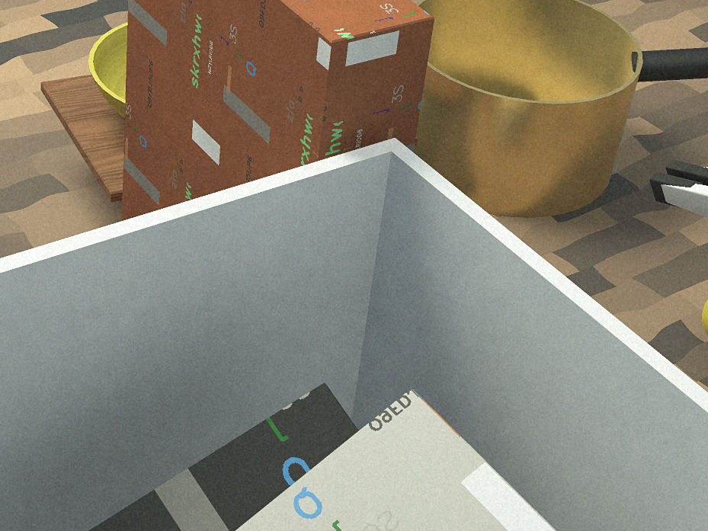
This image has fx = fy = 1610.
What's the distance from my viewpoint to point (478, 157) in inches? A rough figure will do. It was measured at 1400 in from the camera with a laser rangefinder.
That 1400 in doesn't fit this picture. I'd estimate 43 in.
